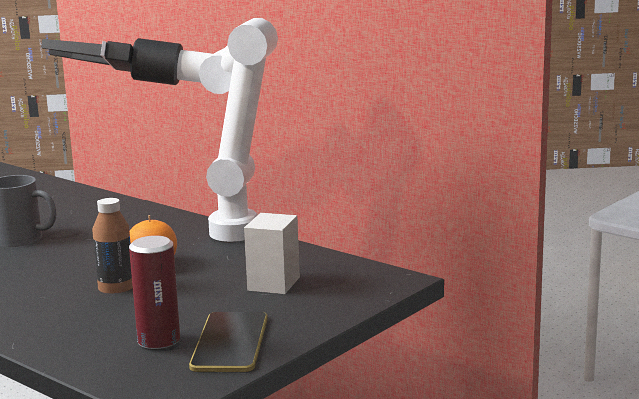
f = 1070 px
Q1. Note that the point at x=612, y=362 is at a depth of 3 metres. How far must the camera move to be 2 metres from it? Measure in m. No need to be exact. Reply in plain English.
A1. Going by the figure you gave, it's 1 metre.

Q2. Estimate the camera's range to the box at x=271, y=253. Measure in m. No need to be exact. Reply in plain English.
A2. The box at x=271, y=253 has a depth from the camera of 1.5 metres.

